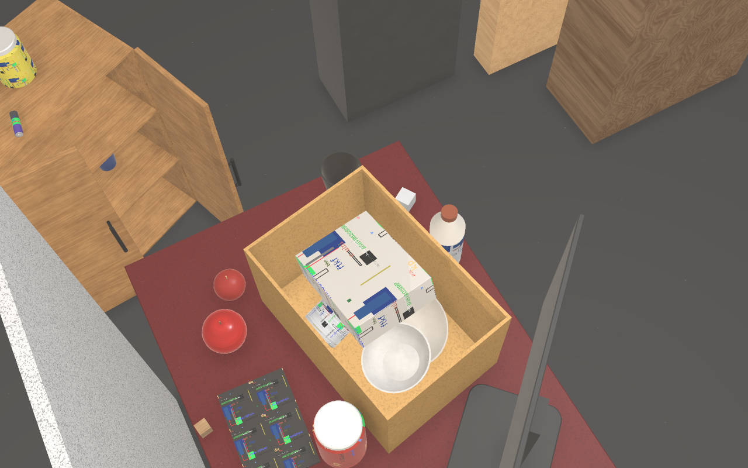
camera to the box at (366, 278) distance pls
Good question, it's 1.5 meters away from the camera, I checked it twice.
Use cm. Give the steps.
Distance = 150.0 cm (from the question)
Answer: 150.0 cm
